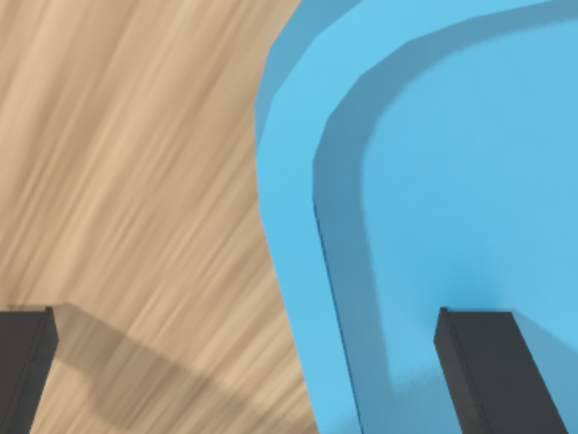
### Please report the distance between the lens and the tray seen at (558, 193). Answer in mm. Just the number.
121

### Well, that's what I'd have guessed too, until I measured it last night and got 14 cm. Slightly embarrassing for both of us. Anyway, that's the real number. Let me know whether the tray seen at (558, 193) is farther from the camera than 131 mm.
yes

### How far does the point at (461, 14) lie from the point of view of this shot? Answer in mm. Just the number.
101

